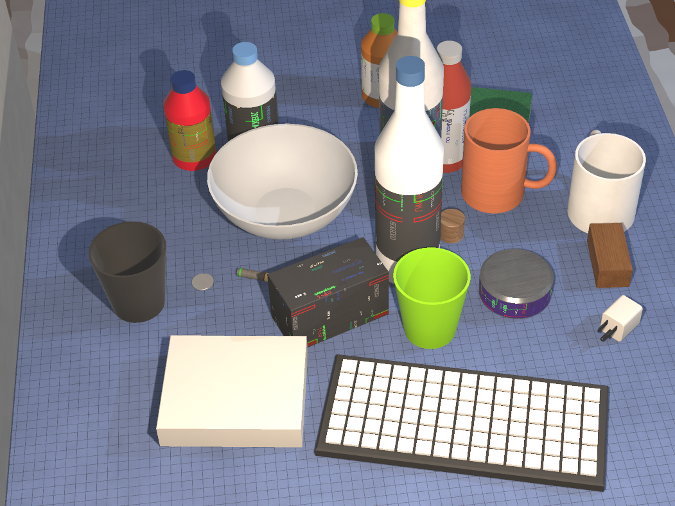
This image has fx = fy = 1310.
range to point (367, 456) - 1.36 m
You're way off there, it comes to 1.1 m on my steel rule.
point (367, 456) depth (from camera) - 1.1 m
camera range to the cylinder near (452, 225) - 1.26 m
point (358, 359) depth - 1.17 m
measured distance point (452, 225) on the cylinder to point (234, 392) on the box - 0.28 m
